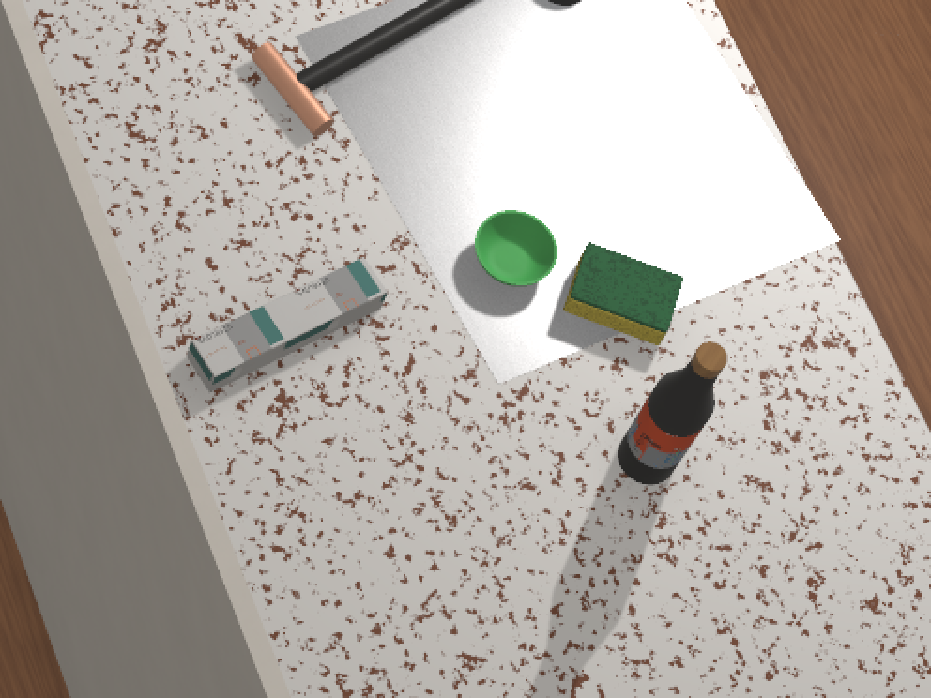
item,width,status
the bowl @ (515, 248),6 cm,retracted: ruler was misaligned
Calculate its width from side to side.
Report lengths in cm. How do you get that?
Distance from the camera ≈ 294.5 cm
Opposite edges: (475, 248), (556, 248)
Size in the image = 556 - 475 = 81 px
Focal length ≈ 2870 px
Real size = distance from the camera × size in the image / focal length = 294.5 × 81 / 2870 = 8.3 cm
